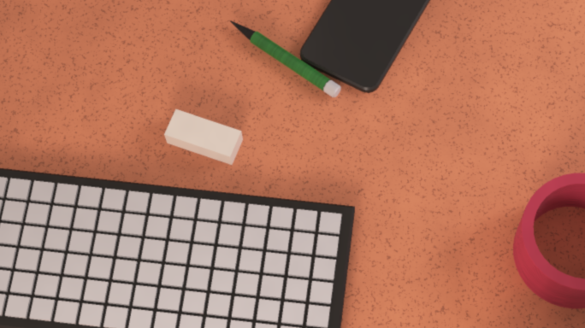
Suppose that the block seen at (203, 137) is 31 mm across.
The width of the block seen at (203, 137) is 31 mm.
